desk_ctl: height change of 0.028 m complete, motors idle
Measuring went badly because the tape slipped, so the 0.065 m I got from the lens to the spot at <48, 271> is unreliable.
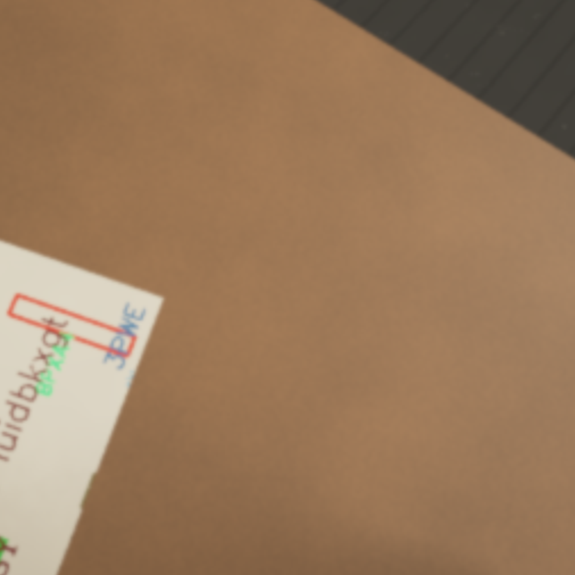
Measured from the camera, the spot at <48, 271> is 0.14 m away.
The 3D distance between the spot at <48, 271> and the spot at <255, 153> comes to 0.04 m.
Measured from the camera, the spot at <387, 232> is 0.152 m away.
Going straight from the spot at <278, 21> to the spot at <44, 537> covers 0.097 m.
